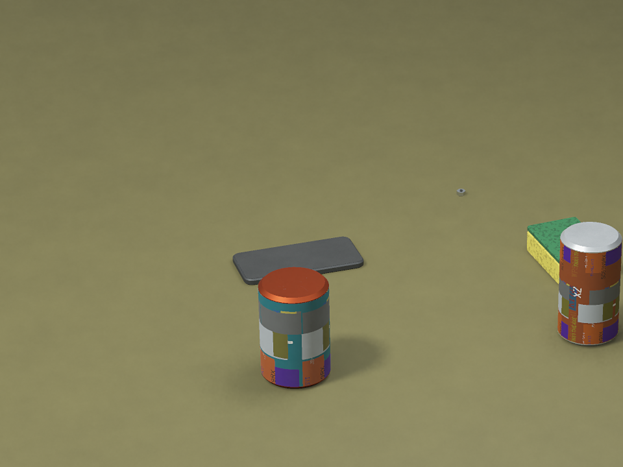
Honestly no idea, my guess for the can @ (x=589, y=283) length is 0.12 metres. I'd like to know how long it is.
The span of the can @ (x=589, y=283) along its longest direction is 0.13 metres.

